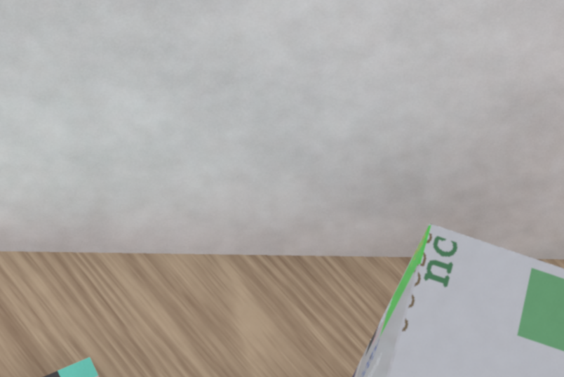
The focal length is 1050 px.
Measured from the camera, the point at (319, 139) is 46.1 cm away.
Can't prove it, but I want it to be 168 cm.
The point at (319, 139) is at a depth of 46.1 cm.
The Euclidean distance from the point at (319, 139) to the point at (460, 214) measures 10.5 cm.
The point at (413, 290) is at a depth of 36 cm.
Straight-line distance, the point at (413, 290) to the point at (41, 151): 18.8 cm.
